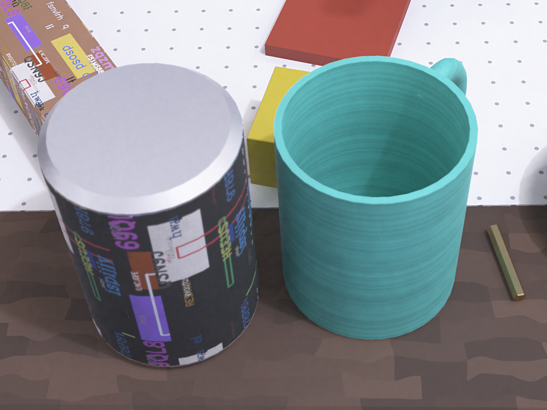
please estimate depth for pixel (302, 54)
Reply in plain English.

52.6 cm, roughly.

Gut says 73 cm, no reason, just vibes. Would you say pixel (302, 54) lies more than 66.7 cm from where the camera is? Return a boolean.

False

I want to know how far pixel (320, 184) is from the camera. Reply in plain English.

The camera is 35.6 cm from pixel (320, 184).

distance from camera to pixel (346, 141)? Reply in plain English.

It's 43.1 cm away.

